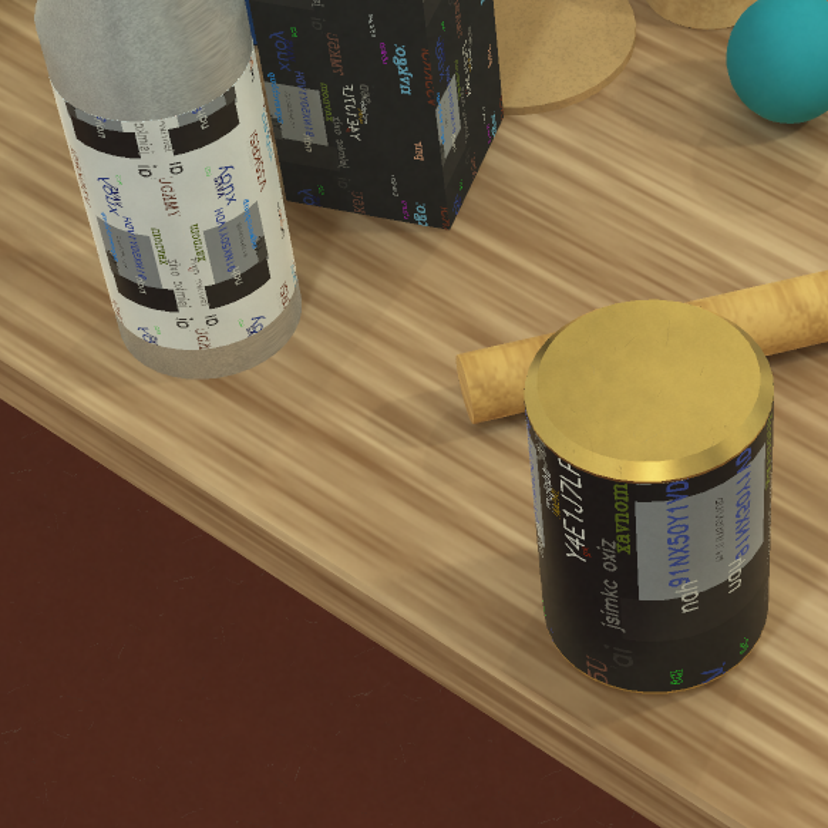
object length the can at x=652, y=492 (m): 0.13
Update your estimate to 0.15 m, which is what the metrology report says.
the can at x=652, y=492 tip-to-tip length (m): 0.15
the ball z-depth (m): 1.08
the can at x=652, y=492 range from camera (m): 0.84
